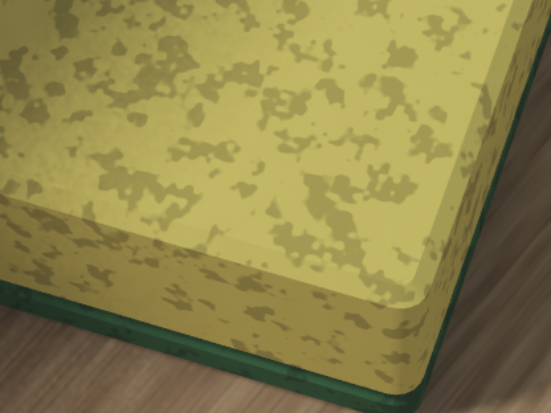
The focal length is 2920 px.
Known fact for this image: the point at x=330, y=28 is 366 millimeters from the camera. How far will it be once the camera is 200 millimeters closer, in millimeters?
166
